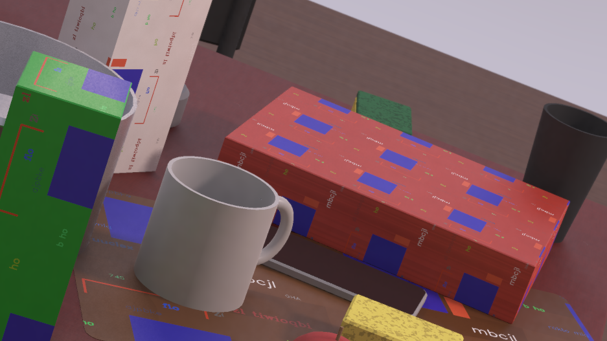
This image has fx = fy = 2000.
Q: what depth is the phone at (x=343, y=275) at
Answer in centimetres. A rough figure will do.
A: ~159 cm
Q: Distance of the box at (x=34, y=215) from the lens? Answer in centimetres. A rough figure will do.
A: ~124 cm
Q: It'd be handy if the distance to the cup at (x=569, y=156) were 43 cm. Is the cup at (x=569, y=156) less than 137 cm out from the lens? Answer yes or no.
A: no
